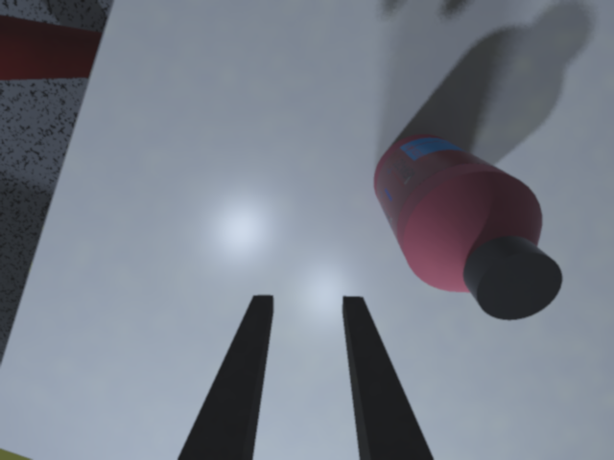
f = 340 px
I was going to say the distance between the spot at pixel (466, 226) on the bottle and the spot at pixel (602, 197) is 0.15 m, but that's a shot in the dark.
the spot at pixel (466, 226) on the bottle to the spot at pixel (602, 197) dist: 0.19 m
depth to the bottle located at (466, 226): 0.14 m
